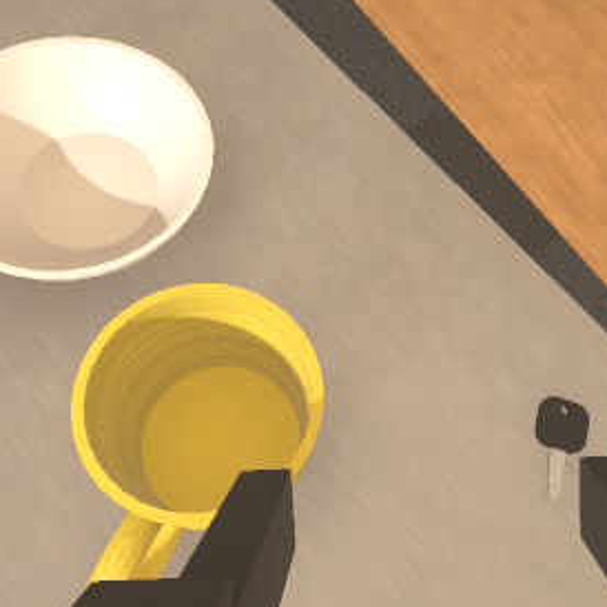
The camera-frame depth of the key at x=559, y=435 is 26 cm.
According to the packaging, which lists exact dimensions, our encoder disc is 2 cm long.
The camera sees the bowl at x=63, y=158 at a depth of 29 cm.
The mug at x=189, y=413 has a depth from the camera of 25 cm.
